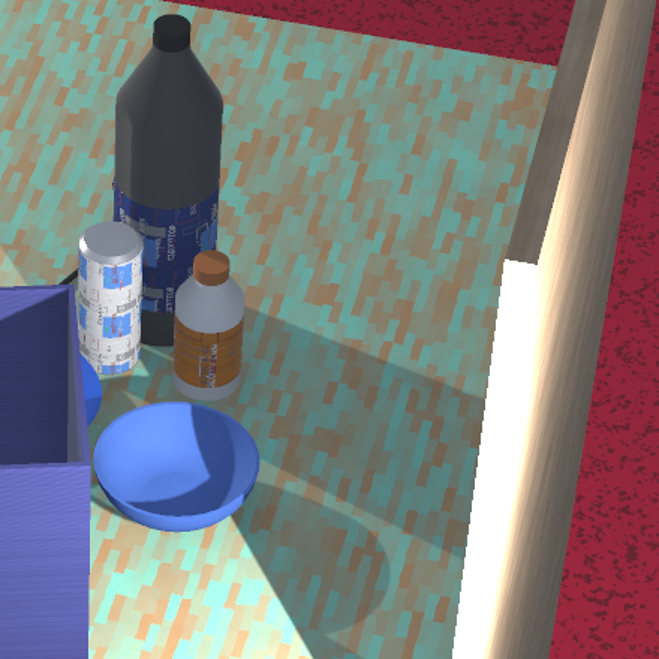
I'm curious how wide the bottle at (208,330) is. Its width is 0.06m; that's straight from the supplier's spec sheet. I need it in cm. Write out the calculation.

Real span = 6.0 cm (as stated)
So the width is 6.0 cm.
